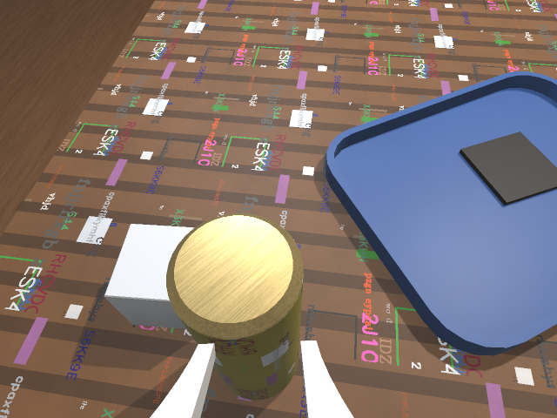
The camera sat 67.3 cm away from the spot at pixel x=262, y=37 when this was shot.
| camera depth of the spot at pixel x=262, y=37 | 67.3 cm |
